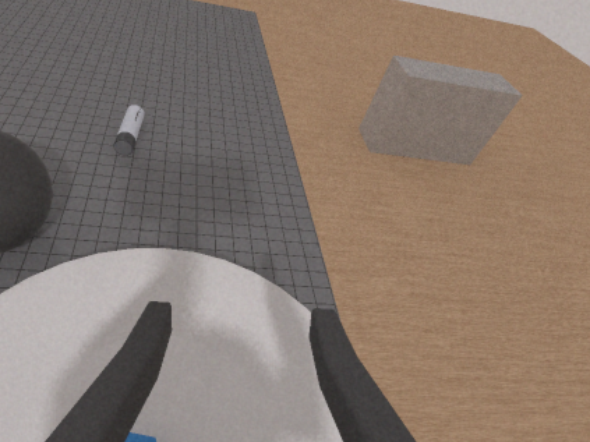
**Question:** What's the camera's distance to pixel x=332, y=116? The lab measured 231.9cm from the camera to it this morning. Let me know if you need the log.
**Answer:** 231.9cm

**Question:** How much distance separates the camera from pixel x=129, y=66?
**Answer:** Approx. 38.5cm

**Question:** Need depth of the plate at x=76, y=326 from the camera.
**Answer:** Approx. 18.7cm

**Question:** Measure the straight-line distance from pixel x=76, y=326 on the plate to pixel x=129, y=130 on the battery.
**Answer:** Approx. 16.1cm

